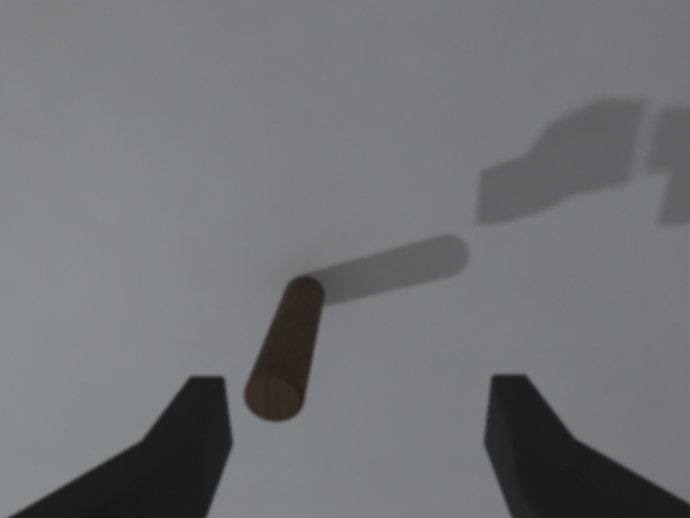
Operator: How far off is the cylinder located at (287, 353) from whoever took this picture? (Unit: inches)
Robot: 5.5
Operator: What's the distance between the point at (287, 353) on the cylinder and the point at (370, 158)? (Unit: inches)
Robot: 3.5
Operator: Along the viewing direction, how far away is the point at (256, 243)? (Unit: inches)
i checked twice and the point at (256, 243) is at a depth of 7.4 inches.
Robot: 7.4
